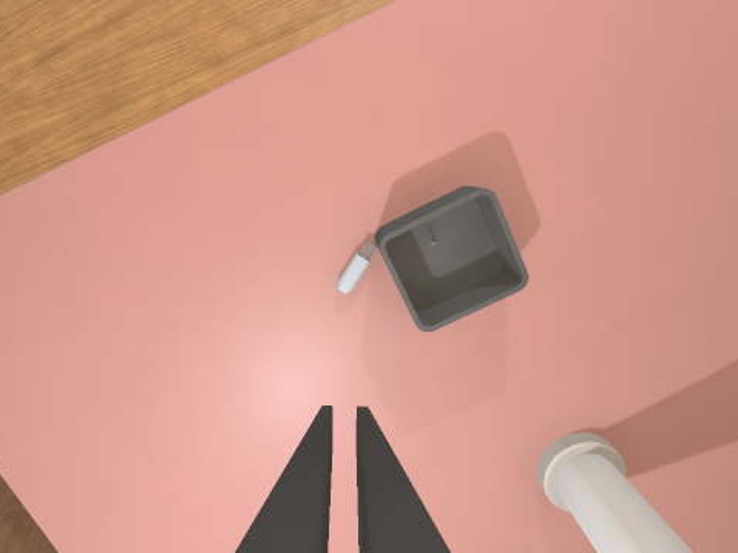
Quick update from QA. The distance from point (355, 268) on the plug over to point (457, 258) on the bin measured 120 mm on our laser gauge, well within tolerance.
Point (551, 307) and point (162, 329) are 472 mm apart.
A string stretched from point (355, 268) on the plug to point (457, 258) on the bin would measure 120 mm.
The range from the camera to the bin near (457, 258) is 541 mm.
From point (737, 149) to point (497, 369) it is 365 mm.
